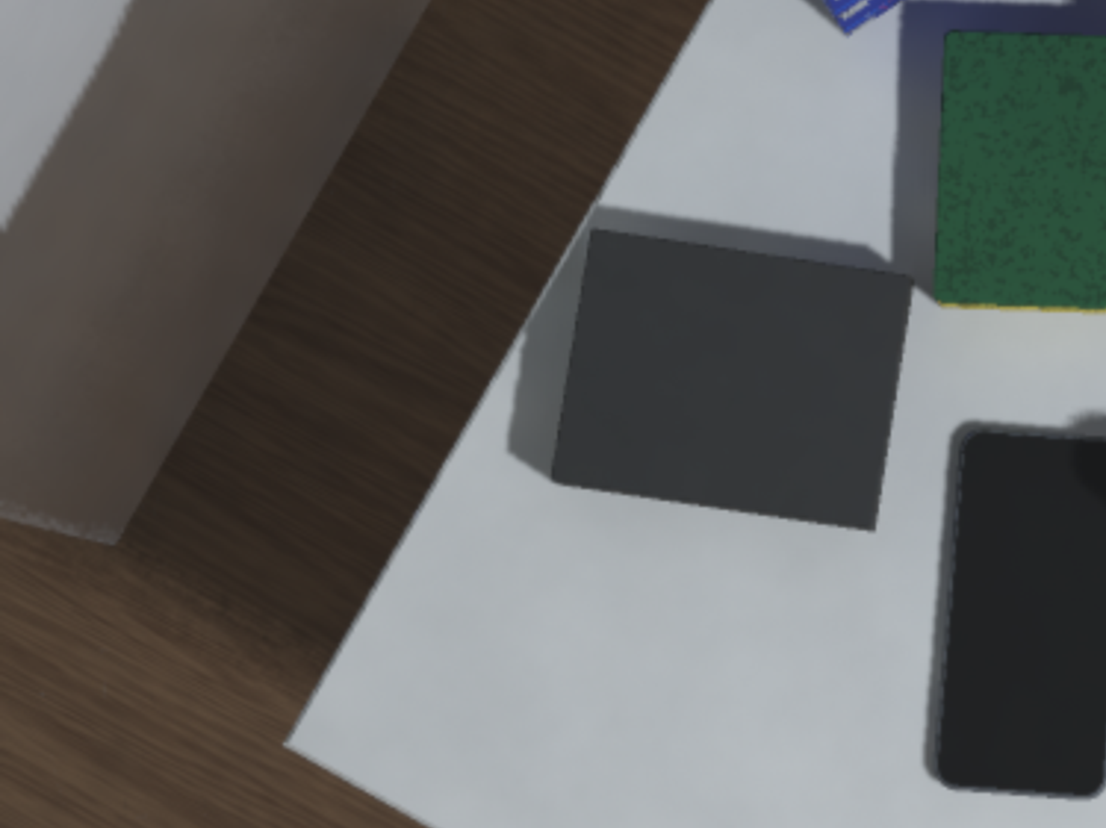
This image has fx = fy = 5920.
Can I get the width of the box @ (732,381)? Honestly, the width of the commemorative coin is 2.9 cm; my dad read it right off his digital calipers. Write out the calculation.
Distance from the camera ≈ 243.1 cm
Edges: (569, 355), (895, 404)
Size in the image = sqrt((895 - 569)^2 + (404 - 355)^2) = 330 px
True size = distance from the camera * size in the image / focal length = 243.1 * 330 / 5920 = 13.6 cm
